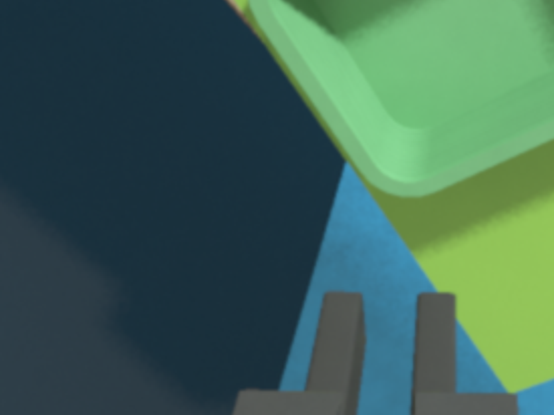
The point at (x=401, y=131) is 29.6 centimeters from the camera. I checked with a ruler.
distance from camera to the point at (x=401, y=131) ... 29.6 centimeters
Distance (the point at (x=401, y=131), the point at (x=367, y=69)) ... 2.8 centimeters
